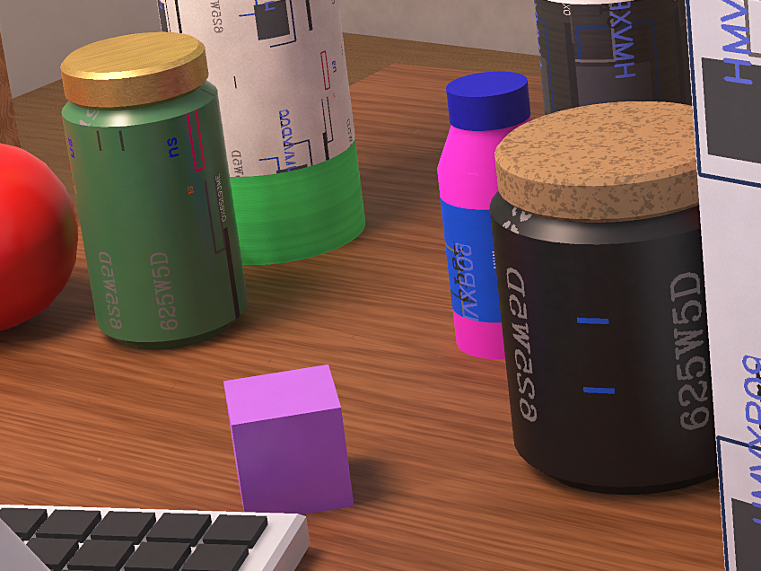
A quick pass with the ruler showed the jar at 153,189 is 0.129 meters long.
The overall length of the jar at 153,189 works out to 0.129 meters.
